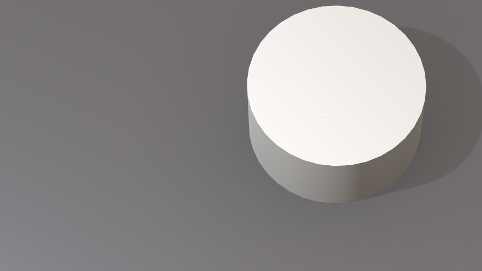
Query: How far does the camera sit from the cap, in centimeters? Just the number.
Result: 56.8
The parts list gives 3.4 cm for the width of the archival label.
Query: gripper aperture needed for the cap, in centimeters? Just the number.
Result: 5.1
